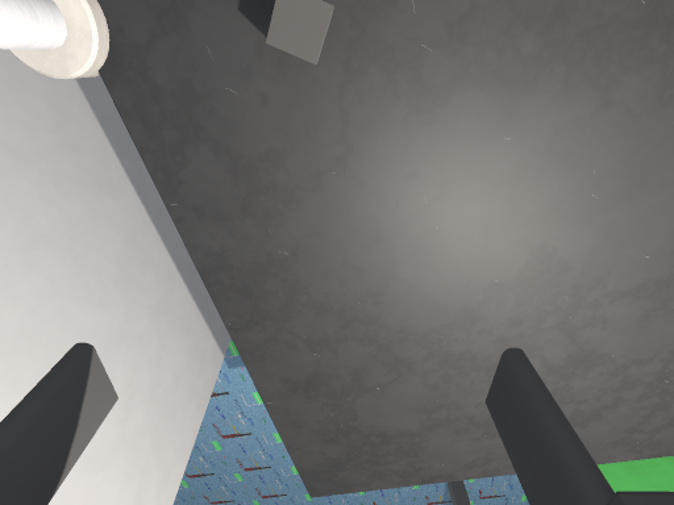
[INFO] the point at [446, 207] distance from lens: 40cm
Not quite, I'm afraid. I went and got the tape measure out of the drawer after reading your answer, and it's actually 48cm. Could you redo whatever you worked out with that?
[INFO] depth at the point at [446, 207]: 48cm
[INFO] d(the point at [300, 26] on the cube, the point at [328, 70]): 7cm
